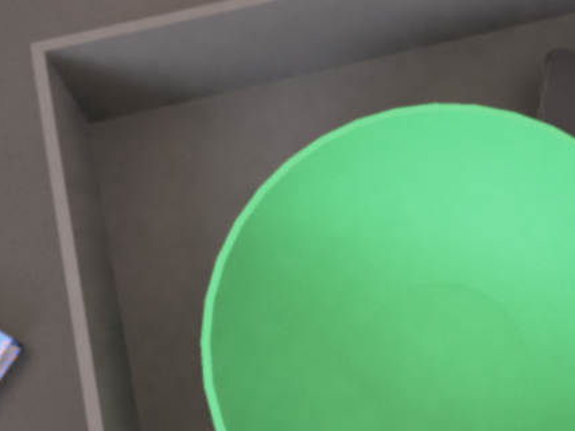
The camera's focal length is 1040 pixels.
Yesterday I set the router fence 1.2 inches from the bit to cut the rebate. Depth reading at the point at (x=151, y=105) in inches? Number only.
20.1
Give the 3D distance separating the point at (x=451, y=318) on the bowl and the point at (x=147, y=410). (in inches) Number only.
5.4
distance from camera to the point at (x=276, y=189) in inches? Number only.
16.6
